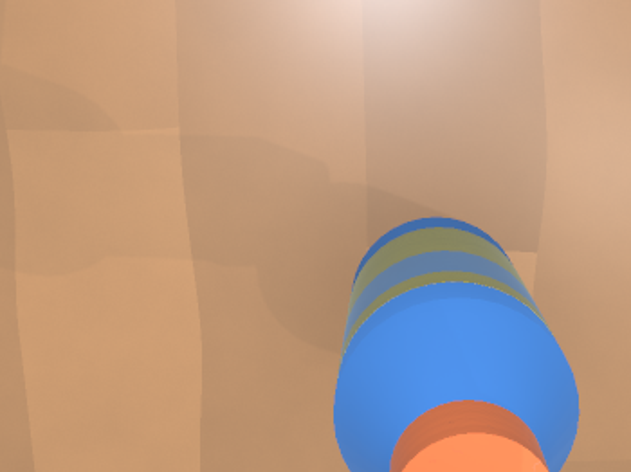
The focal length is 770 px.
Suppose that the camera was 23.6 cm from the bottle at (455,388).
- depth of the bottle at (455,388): 23.6 cm
